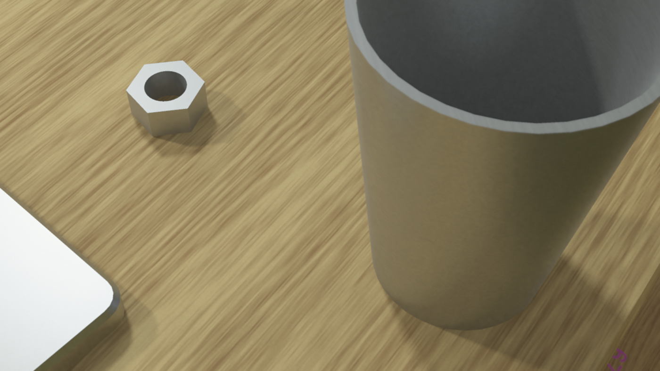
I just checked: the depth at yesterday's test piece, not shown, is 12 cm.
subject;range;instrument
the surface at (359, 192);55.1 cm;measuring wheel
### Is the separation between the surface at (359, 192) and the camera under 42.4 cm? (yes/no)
No

